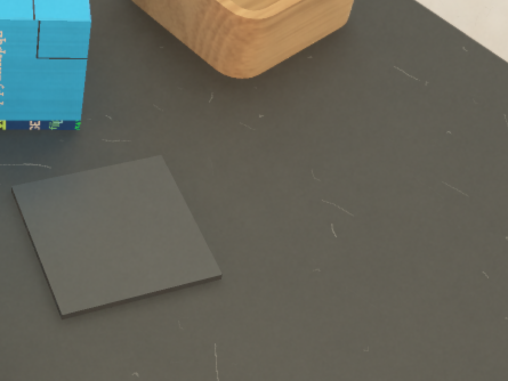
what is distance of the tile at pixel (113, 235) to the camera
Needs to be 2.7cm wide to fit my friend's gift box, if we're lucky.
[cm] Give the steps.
True size ~ 7.4 cm
Opposite edges: (35, 253), (190, 213)
Apparent size = sqrt((190 - 35)**2 + (253 - 213)**2) = 160 px
Focal length ~ 1200 px
Distance from the camera = focal length * true size / apparent size = 1200 * 7.4 / 160 = 55.5 cm
